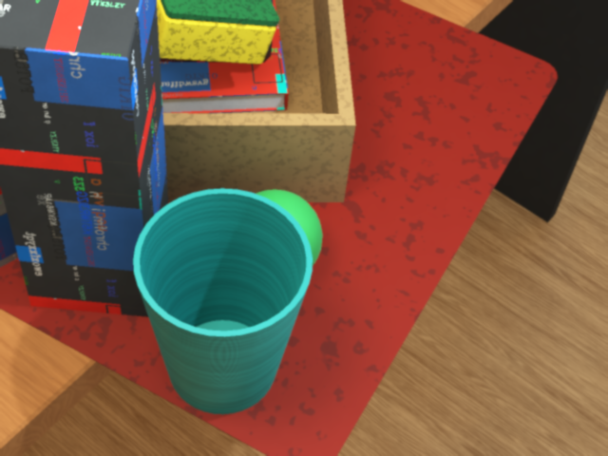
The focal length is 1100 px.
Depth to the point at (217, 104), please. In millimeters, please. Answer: 737 mm
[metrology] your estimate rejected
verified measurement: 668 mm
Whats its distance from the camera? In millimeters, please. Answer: 668 mm
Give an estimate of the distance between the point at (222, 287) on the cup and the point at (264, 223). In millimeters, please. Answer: 58 mm
